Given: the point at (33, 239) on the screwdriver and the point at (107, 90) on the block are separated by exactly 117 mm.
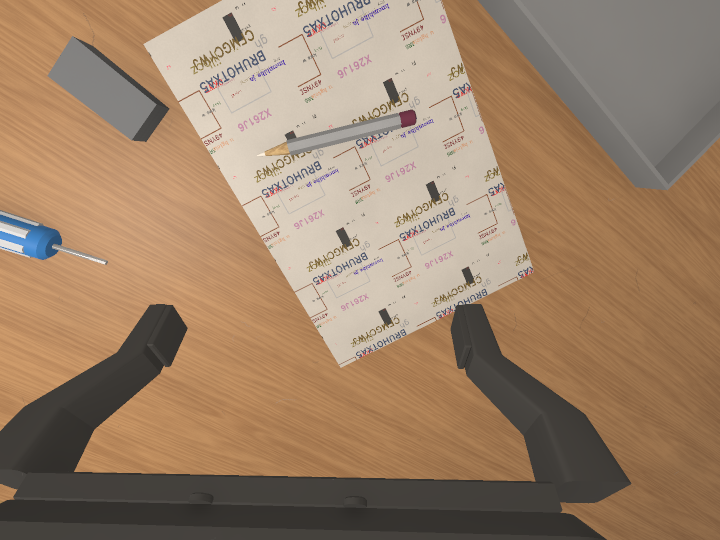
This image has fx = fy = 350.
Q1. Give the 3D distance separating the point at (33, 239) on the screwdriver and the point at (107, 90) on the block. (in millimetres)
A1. 117 mm.

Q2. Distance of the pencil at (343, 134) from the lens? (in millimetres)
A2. 230 mm.

